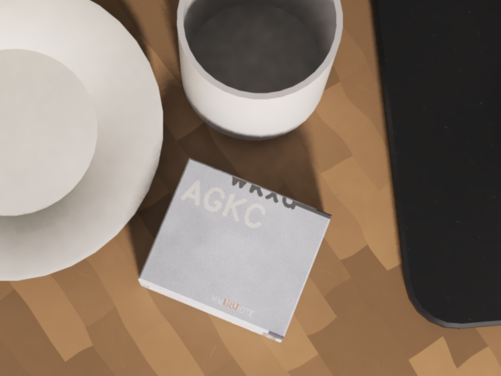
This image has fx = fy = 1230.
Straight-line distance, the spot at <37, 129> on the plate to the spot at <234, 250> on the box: 12.7 centimeters.
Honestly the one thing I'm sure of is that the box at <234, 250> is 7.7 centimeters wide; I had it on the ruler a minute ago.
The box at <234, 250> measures 7.7 centimeters across.
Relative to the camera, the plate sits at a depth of 65.1 centimeters.
